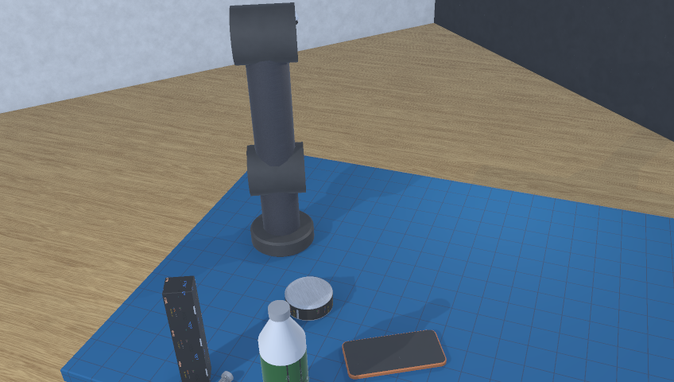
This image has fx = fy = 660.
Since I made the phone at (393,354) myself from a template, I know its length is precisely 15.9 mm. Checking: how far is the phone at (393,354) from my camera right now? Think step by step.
15.9 mm can't be right, so I'll go by the picture.
Actual span ≈ 15.9 cm
Endpoints: (345, 361), (441, 347)
Apparent span = sqrt((441 - 345)^2 + (361 - 347)^2) = 97 px
Depth = focal length * actual span / apparent span = 660 * 15.9 / 97 = 108.2 cm
